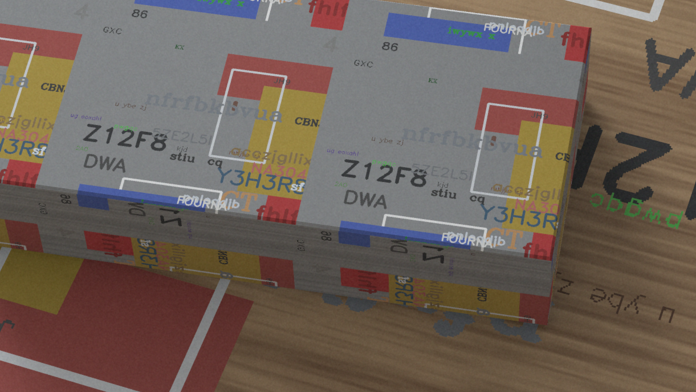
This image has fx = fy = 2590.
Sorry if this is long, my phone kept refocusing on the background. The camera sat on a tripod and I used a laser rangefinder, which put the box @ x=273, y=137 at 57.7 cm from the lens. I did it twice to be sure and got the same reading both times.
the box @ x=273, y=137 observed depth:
57.7 cm
